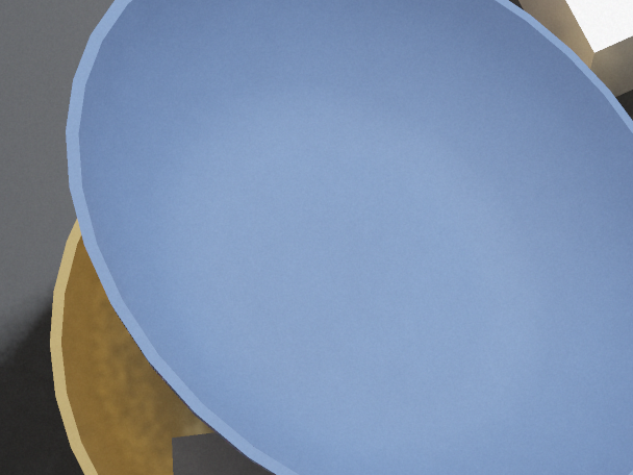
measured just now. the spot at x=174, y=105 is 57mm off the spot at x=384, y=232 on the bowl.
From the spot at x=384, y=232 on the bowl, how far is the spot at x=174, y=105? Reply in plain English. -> You said it's 57mm.
